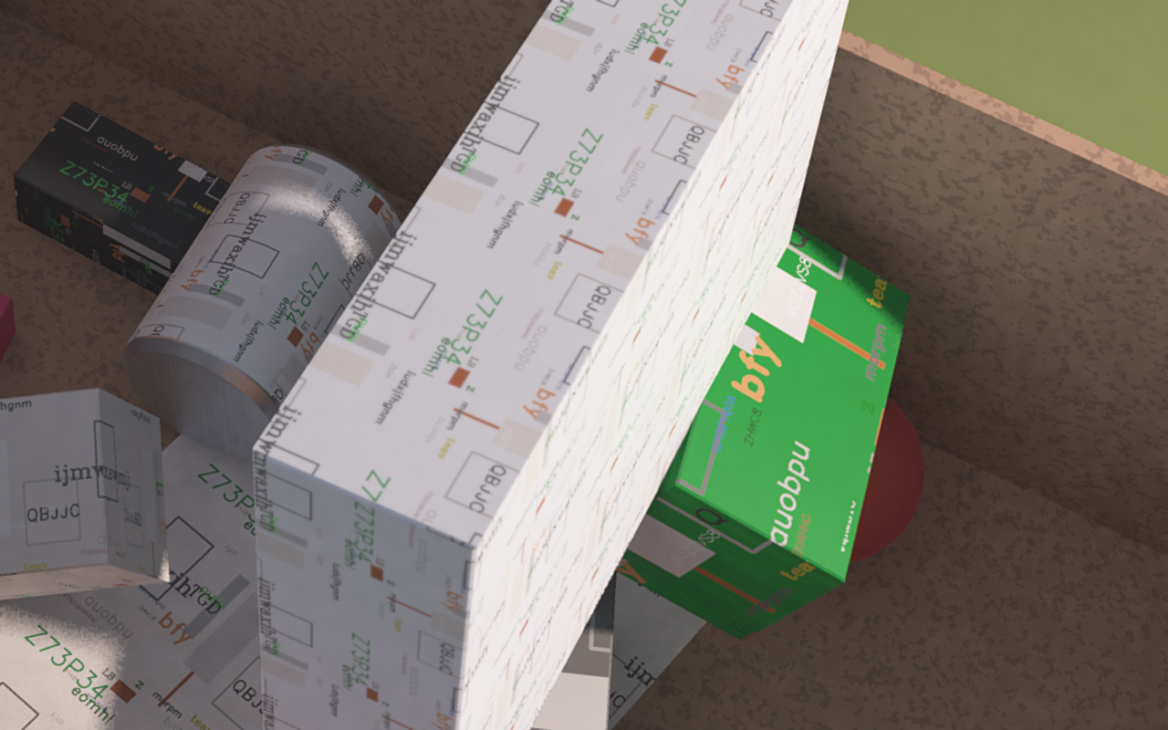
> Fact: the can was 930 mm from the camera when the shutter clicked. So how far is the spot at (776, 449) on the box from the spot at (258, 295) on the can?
I get 218 mm.
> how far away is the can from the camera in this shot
The camera is 930 mm from the can.
